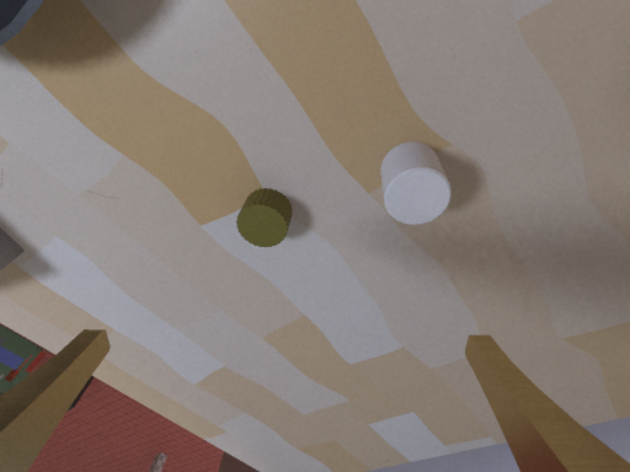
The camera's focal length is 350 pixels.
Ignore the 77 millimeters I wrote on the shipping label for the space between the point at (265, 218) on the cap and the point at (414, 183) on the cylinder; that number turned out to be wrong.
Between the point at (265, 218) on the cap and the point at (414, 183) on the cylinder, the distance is 71 millimeters.
